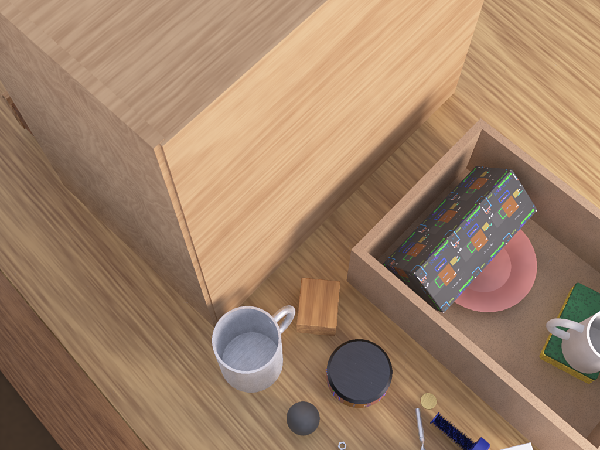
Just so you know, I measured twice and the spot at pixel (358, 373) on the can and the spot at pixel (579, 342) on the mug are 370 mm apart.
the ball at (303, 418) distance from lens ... 1413 mm
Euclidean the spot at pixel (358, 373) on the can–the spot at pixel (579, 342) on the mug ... 370 mm
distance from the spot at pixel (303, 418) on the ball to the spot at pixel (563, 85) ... 870 mm
